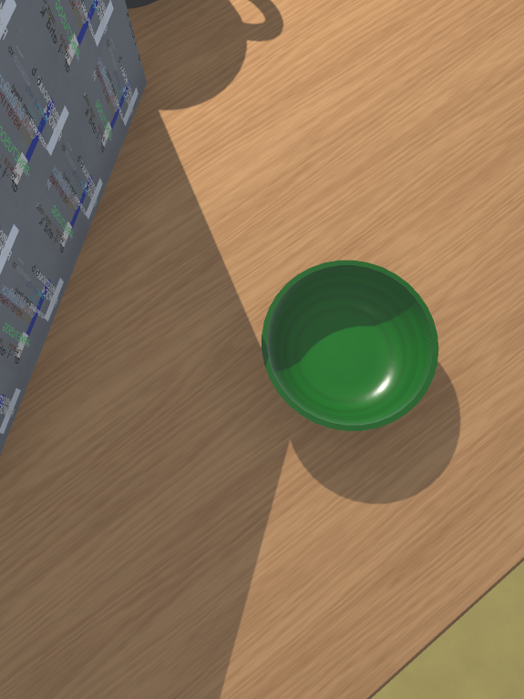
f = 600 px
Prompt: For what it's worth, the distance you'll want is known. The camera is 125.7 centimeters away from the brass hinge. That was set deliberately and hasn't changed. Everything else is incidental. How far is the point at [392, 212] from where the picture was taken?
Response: Around 36.3 centimeters.

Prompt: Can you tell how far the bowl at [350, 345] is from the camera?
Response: 33.7 centimeters or so.

